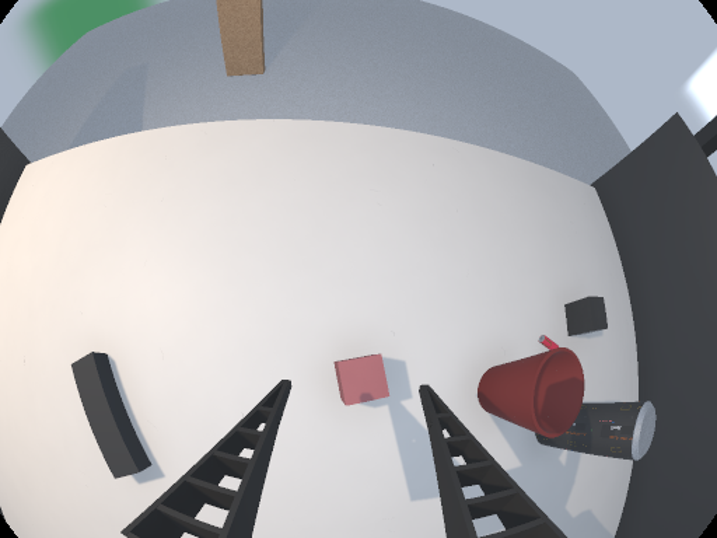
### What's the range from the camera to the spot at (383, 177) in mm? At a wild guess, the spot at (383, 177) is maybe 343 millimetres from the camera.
The spot at (383, 177) sits about 287 millimetres away.

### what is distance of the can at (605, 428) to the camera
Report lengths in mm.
132 millimetres or so.

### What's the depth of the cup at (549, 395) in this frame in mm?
Maybe 184 millimetres.

